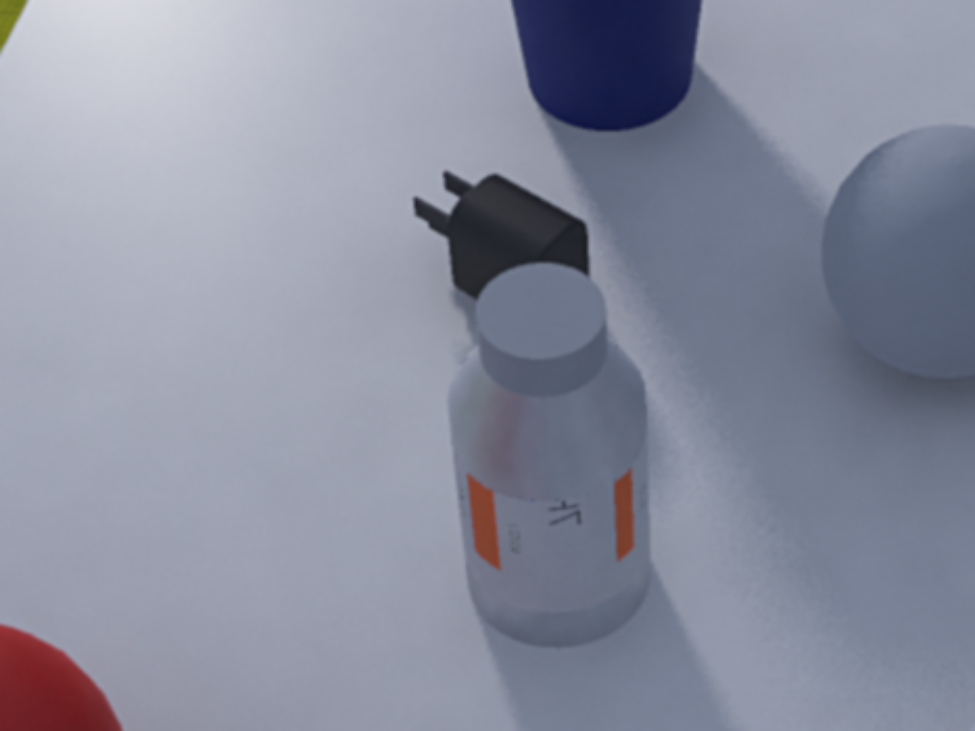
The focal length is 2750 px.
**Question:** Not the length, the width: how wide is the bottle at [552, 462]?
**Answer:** ~4.6cm

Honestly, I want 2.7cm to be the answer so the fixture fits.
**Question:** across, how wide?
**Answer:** ~4.6cm

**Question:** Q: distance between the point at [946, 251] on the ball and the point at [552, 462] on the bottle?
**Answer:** ~12.7cm

